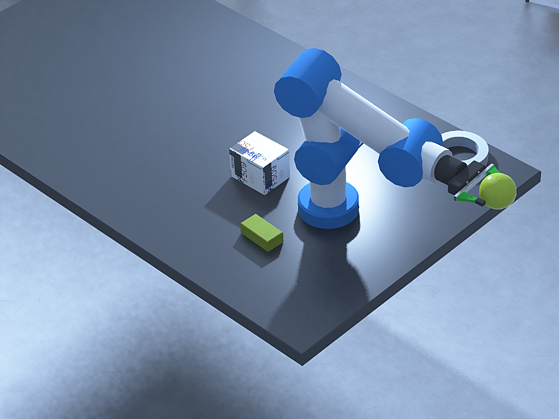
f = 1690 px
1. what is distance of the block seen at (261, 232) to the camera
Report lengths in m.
Approx. 3.1 m
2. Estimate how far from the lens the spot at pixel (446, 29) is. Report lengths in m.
Approx. 4.7 m
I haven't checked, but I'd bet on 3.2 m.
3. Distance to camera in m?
Approx. 4.7 m
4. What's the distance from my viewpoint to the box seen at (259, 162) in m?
Approx. 3.2 m
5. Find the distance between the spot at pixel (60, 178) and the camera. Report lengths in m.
Approx. 3.3 m
